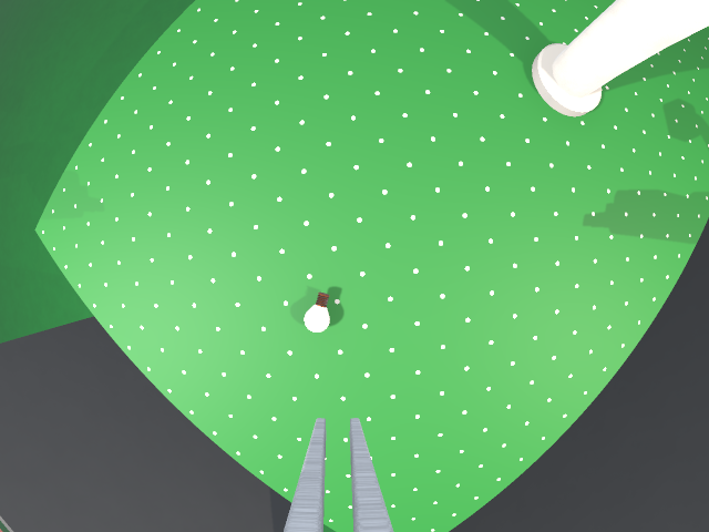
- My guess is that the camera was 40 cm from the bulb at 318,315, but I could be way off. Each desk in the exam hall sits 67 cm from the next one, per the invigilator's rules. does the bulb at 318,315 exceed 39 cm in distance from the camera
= No
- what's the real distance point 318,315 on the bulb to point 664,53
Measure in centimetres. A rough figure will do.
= 62
